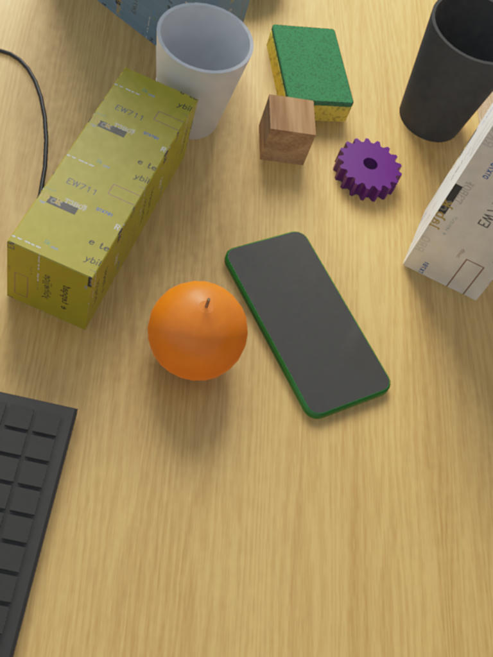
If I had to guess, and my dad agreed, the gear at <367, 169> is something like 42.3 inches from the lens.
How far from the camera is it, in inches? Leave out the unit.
32.2

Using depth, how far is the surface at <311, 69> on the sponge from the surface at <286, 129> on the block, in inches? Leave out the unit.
3.9

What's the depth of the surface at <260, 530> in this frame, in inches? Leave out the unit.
25.3

